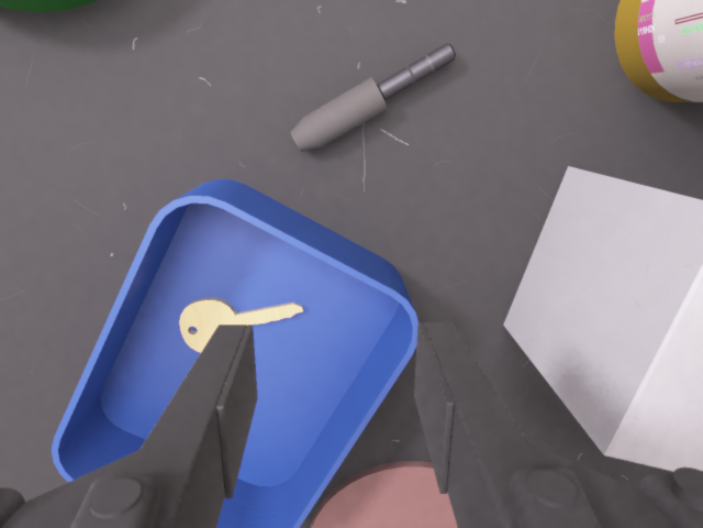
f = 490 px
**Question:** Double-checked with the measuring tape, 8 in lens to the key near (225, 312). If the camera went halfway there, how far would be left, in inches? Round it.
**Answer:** 4 in

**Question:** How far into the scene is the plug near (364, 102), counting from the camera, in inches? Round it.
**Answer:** 7 in

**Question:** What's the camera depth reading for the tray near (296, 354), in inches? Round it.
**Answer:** 8 in

